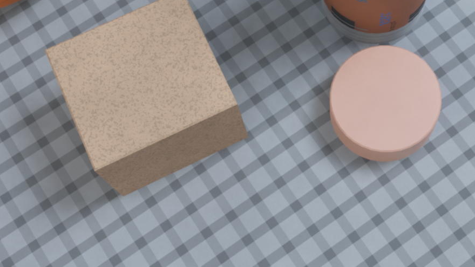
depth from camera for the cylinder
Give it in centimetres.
42 centimeters
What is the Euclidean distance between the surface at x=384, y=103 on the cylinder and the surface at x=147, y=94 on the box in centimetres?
11 centimeters
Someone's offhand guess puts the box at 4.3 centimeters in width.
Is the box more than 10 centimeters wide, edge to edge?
no
